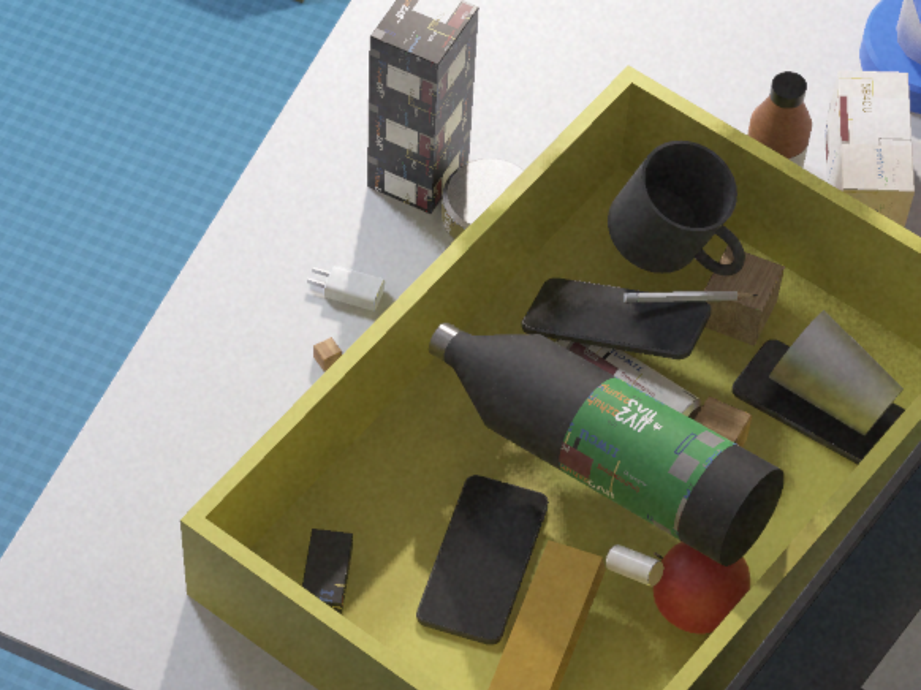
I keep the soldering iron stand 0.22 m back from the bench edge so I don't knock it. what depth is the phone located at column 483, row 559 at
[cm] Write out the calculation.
Actual size ~ 7.4 cm
Opposite edges: (441, 544), (525, 574)
Size in the image = sqrt((525 - 441)**2 + (574 - 544)**2) = 89 px
Focal length ~ 2820 px
Depth = focal length * actual size / size in the image = 2820 * 7.4 / 89 = 234.5 cm
